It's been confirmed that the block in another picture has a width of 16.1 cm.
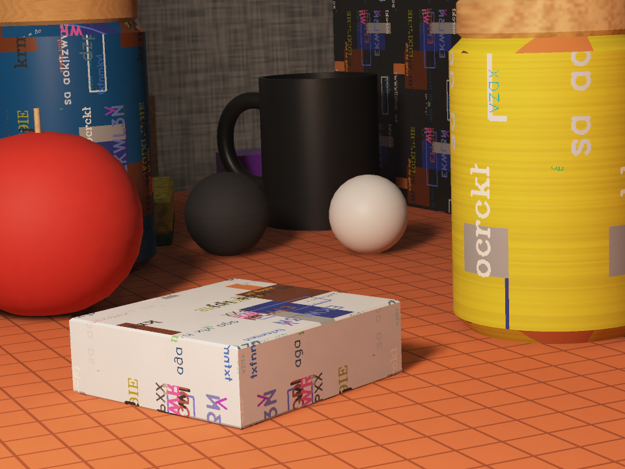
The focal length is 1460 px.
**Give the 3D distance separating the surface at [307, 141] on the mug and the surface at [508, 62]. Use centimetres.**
29.6

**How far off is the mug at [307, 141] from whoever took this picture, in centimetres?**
80.7

